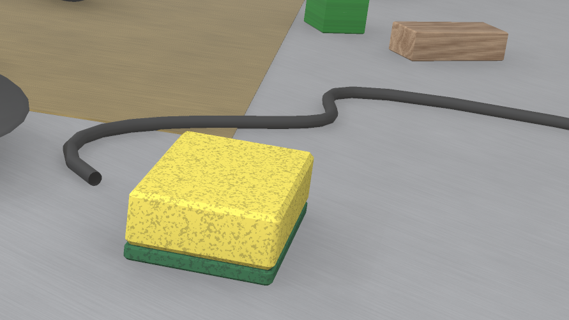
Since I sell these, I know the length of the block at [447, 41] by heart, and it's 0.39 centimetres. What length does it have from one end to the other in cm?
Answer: I think there's been a mix-up: it looks like 8 centimetres, not 0.39 centimetres.
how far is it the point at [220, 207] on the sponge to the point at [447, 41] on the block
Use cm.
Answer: They're about 42 centimetres apart.
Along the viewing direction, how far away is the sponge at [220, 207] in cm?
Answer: Roughly 53 centimetres.
